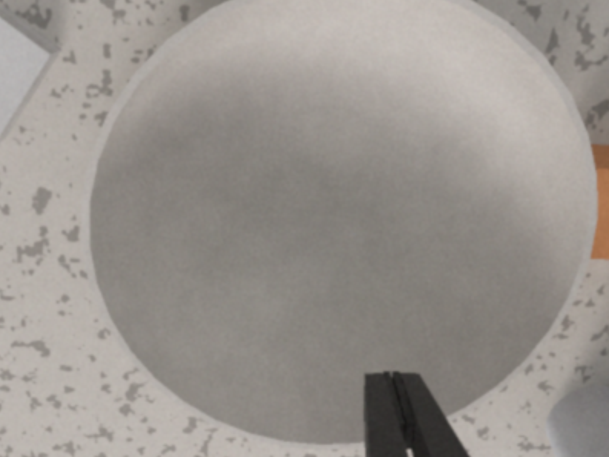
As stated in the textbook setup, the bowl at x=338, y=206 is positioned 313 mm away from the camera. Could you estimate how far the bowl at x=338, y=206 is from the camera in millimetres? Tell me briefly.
The answer is 313 mm.
